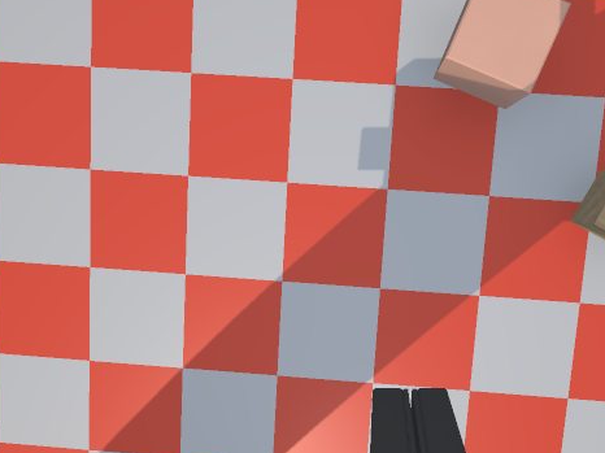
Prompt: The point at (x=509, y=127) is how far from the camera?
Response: 220 millimetres

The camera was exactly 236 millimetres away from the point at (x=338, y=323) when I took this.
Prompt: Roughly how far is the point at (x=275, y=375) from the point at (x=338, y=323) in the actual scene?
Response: 41 millimetres

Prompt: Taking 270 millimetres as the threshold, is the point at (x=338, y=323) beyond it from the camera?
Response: no

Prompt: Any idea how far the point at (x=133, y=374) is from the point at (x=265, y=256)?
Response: 92 millimetres

